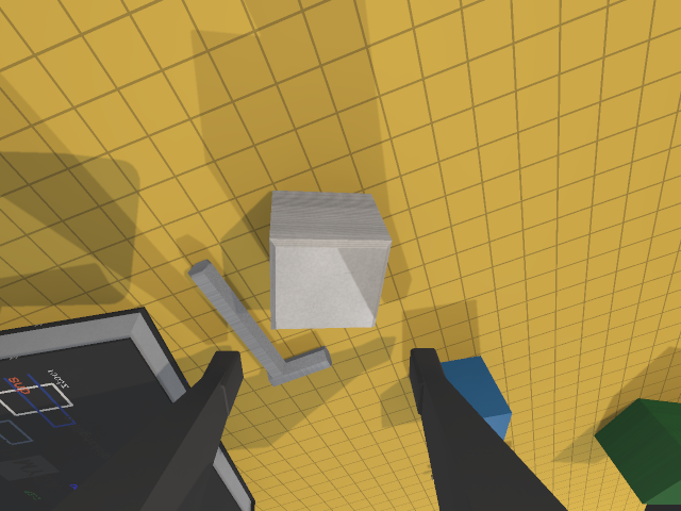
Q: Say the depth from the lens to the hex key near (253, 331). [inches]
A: 5.4 in.
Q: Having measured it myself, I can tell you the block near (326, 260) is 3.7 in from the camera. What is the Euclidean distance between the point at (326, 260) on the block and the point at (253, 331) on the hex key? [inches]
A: 2.3 in.
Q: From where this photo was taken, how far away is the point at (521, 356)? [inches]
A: 7 in.
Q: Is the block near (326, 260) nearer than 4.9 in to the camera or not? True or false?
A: True.
